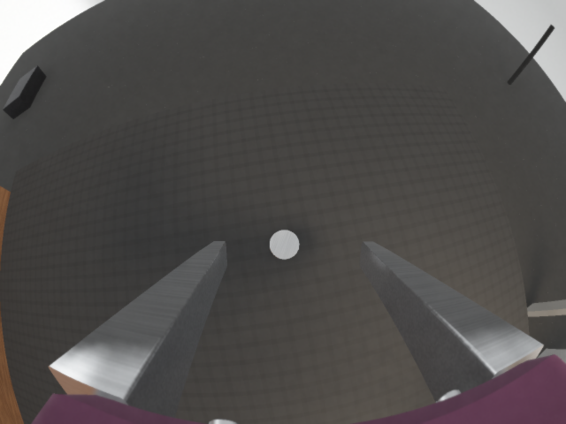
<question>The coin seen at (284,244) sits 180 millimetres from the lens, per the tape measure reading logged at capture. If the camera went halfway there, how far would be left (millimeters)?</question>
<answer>90 millimetres</answer>
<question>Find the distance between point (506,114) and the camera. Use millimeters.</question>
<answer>1258 millimetres</answer>
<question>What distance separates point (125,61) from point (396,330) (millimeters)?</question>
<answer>2206 millimetres</answer>
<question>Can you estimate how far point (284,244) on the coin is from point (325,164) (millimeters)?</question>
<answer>77 millimetres</answer>
